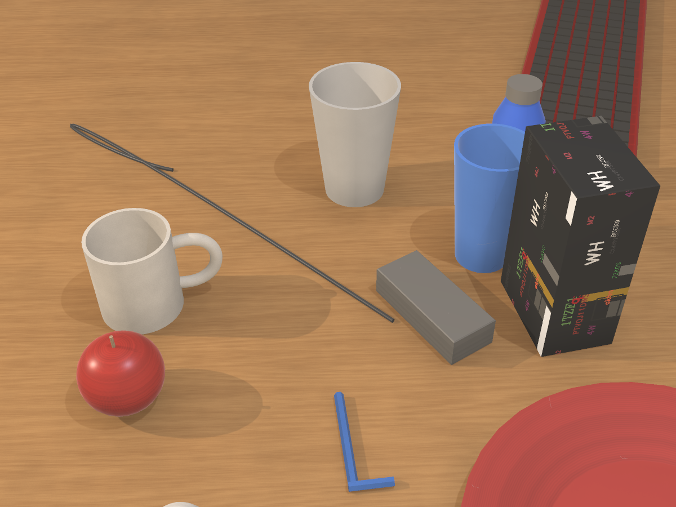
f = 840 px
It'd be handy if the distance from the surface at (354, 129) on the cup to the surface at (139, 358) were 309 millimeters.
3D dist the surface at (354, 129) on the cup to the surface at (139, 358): 272 millimeters
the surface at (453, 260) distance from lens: 732 millimeters
